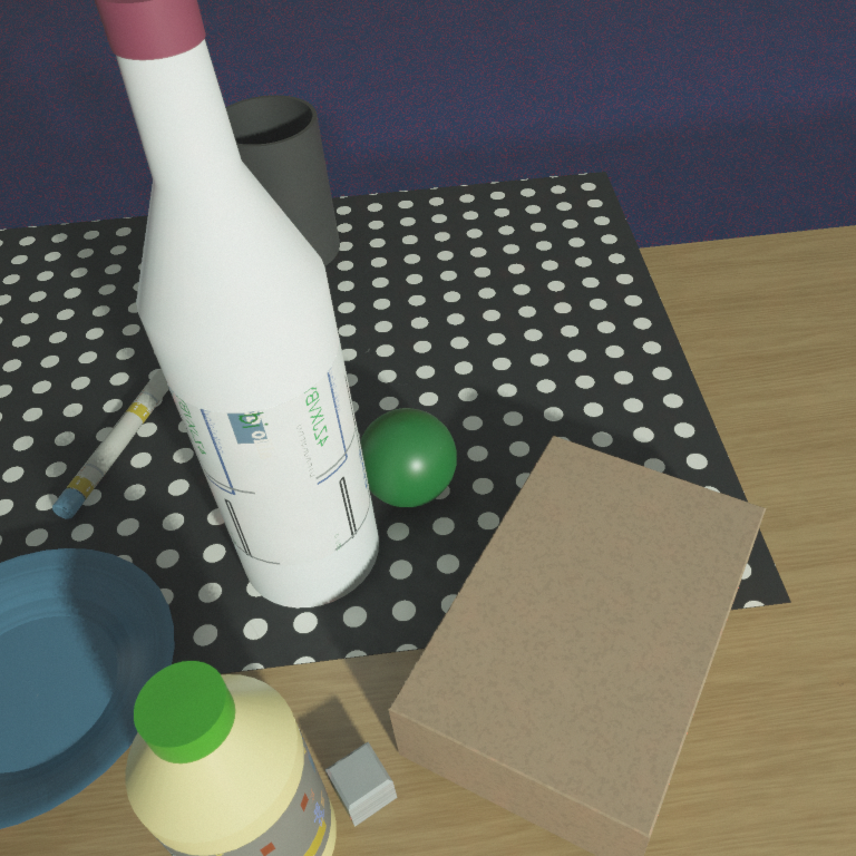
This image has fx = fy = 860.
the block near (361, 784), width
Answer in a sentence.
The true width of the block near (361, 784) is 0.022 meters.
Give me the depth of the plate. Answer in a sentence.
The plate has a depth from the camera of 0.428 meters.
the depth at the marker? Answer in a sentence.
The z-distance from the camera to the marker is 0.527 meters.
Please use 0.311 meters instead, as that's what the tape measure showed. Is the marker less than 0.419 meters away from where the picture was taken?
yes
